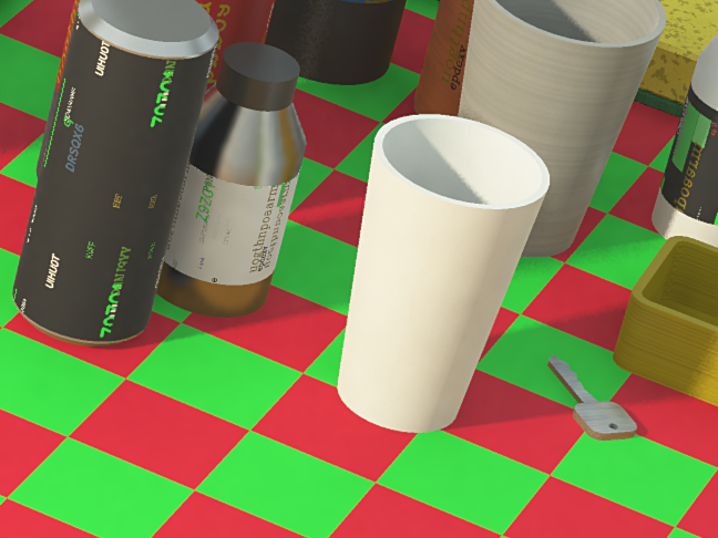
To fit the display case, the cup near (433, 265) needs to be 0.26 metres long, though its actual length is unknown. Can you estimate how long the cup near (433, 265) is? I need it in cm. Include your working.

Distance ≈ 203.8 cm
Endpoints: (360, 415), (477, 122)
Span in the image = √((477 − 360)² + (415 − 122)²) = 315 px
Focal length ≈ 5380 px
Physical span = distance × span in the image ÷ focal length = 203.8 × 315 ÷ 5380 = 11.9 cm
